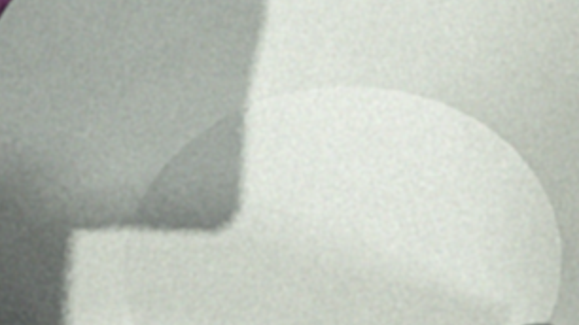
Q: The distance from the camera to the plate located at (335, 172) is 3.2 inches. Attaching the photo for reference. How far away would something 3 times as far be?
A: 9.6 inches.
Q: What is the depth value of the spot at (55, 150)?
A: 3 inches.
